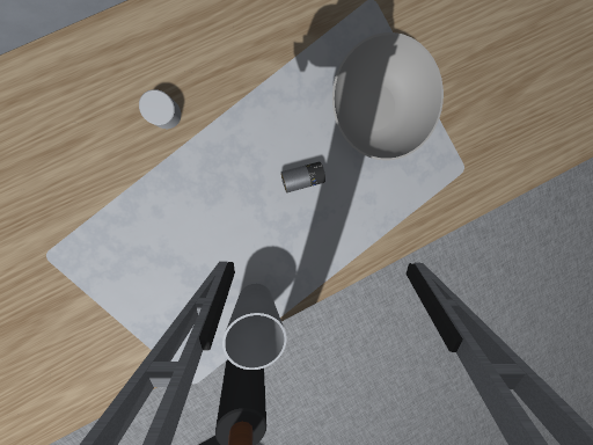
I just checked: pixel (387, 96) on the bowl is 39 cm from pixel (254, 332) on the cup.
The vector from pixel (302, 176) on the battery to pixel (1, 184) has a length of 38 cm.
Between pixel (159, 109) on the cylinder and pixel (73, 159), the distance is 14 cm.
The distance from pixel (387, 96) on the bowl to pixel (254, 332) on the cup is 39 cm.
